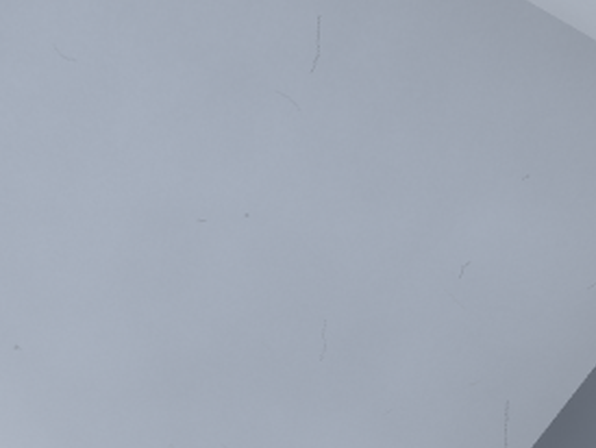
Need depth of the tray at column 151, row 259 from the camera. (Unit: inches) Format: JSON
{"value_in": 5}
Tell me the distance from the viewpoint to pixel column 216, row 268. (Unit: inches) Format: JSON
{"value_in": 5.2}
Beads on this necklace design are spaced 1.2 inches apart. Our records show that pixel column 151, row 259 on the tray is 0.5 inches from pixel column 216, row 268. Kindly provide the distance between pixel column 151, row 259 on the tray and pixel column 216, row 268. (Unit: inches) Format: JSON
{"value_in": 0.5}
